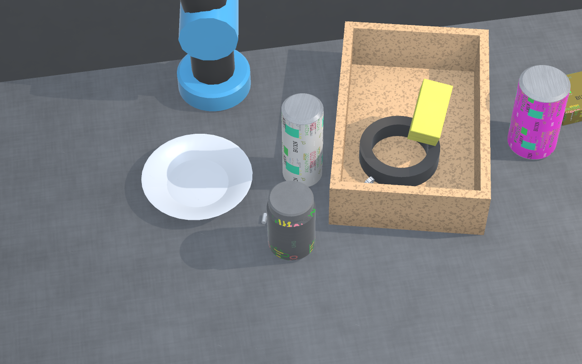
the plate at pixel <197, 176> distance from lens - 1.6 m.
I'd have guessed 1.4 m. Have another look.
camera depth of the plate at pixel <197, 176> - 1.6 m.
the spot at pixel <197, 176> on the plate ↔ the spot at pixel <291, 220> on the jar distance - 0.2 m.
